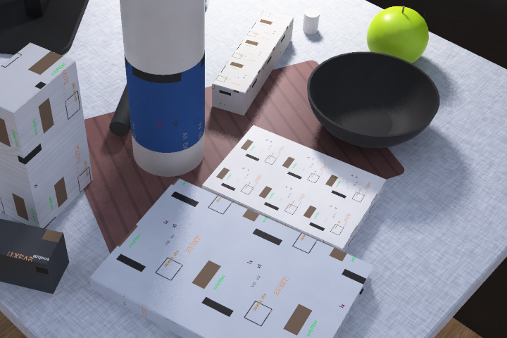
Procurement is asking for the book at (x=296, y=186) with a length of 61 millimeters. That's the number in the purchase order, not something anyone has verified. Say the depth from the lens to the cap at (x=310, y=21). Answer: Close to 1123 millimeters.
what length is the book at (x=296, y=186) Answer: Estimated 179 millimeters.
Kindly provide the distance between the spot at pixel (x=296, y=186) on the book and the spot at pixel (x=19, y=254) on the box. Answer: About 320 millimeters apart.
